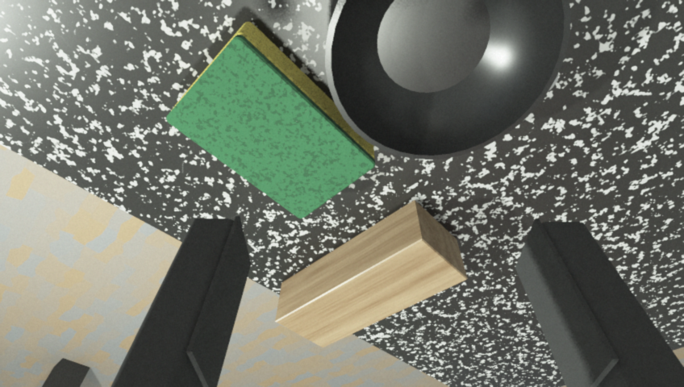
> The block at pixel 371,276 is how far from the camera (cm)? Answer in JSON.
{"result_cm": 29.5}
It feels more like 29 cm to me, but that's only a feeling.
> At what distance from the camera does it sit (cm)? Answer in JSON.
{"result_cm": 29.5}
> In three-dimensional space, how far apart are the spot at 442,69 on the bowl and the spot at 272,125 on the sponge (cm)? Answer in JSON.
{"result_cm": 10.7}
